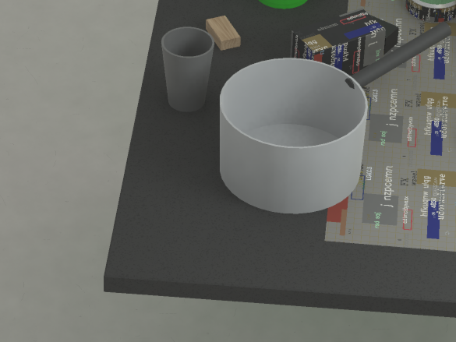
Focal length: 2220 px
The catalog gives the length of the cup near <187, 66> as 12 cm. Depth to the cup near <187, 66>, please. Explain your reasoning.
True span = 12.0 cm (as stated)
Edge pixels: (187, 26), (187, 111)
Span in pixels = 111 - 26 = 85 px
Depth = focal length * true span / span in pixels = 2220 * 12.0 / 85 = 313.4 cm
